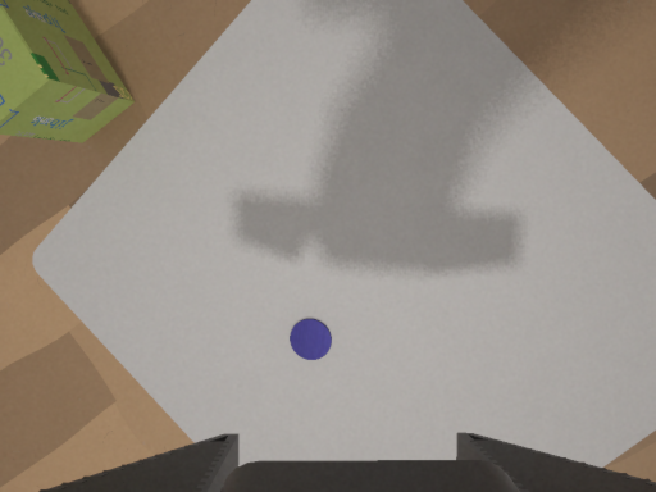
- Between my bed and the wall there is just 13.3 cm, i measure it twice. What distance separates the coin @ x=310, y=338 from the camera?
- Maybe 28.1 cm.
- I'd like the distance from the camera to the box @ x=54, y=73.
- About 22.4 cm.
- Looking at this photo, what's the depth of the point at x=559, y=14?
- Maybe 24.2 cm.
